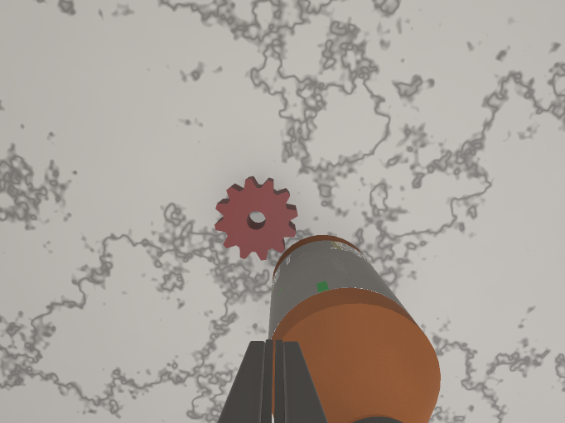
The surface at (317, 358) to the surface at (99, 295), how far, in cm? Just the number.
18.7
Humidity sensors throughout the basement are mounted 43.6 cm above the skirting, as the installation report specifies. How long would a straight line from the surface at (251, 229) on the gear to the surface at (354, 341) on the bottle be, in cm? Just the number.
10.9
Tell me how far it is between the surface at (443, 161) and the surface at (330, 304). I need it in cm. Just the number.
14.6
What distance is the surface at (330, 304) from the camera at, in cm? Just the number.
13.6
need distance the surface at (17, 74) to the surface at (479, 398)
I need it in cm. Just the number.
38.8
